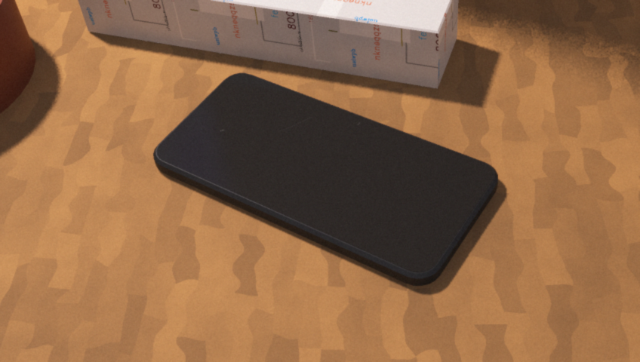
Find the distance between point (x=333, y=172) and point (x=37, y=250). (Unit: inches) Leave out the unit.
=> 5.3
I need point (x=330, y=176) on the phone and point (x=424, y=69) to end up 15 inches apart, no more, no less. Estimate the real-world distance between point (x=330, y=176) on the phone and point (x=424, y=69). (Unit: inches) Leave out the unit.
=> 3.1
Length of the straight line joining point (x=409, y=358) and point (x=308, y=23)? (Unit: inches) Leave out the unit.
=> 7.1
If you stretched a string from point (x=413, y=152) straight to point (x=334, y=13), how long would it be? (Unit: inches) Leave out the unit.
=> 3.3
